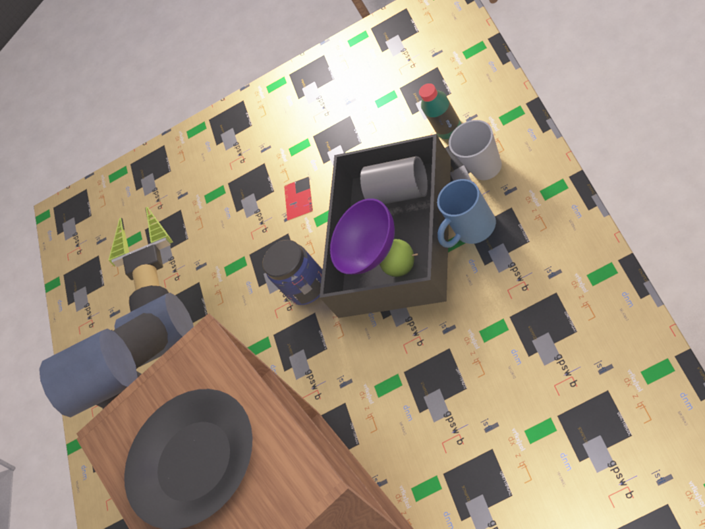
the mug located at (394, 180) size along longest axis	0.12 meters
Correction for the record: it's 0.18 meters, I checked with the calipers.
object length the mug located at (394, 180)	0.18 meters
